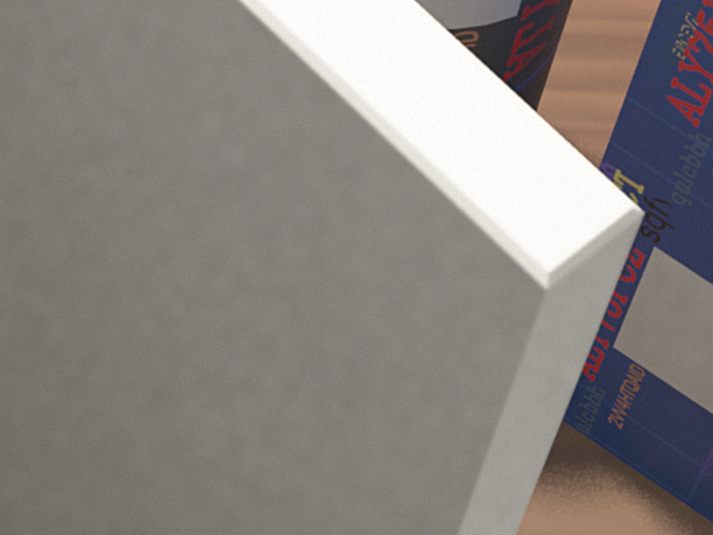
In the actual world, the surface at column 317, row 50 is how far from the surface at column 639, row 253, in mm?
255
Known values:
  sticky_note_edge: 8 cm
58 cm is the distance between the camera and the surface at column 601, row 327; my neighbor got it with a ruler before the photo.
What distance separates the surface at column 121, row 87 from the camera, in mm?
340
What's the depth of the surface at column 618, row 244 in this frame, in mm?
303
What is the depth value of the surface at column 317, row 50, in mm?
306
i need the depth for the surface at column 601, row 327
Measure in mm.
580
